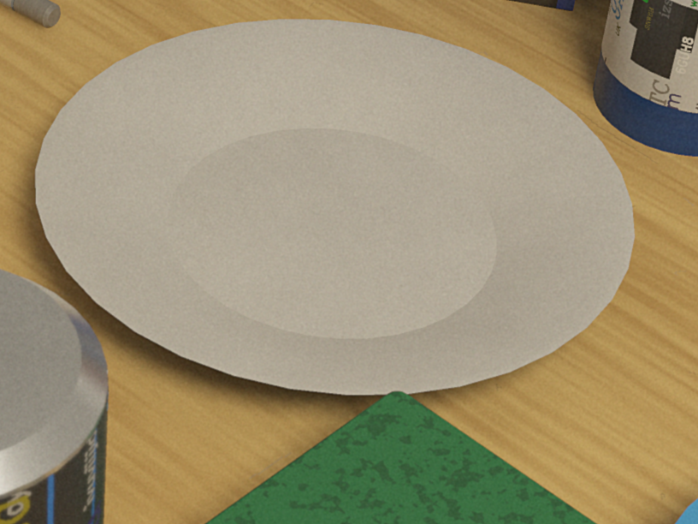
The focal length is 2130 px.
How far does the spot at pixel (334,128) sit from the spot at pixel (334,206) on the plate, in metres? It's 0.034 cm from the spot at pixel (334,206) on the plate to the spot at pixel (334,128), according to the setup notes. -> Roughly 0.034 m. The 0.034 cm figure must have the wrong number or unit.
